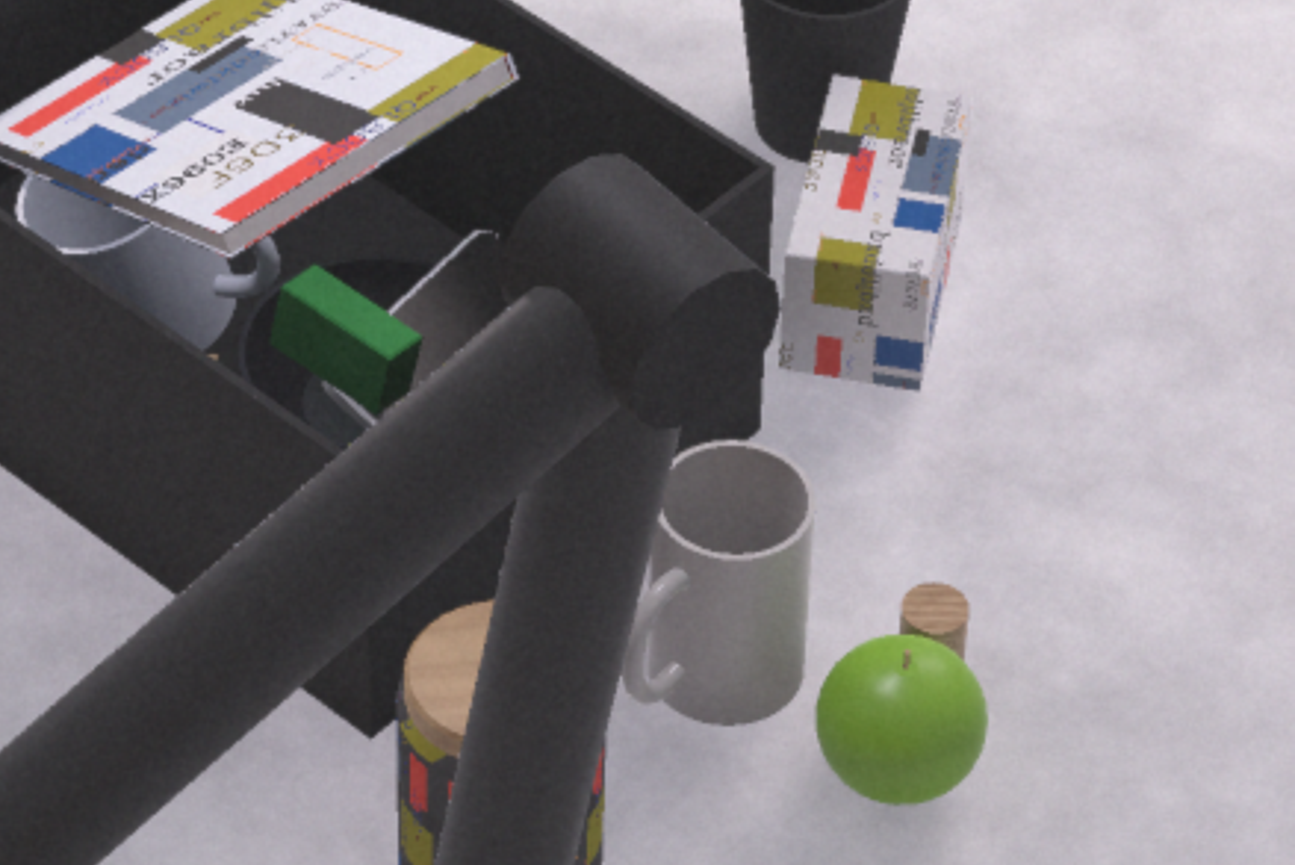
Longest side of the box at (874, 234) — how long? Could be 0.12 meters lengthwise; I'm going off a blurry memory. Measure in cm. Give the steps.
Depth ≈ 254.6 cm
Edge pixels: (842, 375), (906, 87)
Span in the image = √((906 - 842)² + (375 - 87)²) = 295 px
Focal length ≈ 5400 px
Physical span = depth × span in the image / focal length = 254.6 × 295 / 5400 = 13.9 cm
